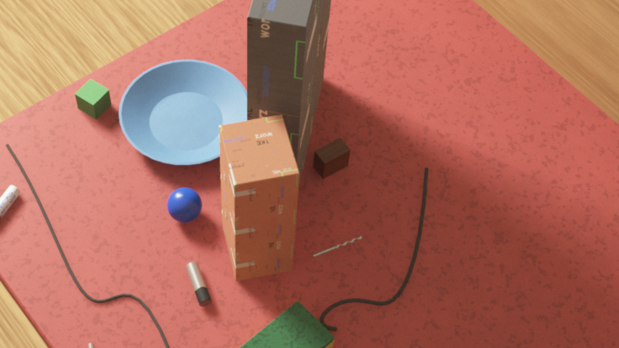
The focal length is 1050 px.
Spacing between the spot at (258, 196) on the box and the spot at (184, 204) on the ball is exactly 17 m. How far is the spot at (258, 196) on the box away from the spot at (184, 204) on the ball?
That 17 m doesn't fit this picture. I'd estimate 17 centimetres.

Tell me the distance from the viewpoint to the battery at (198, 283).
Roughly 113.5 centimetres.

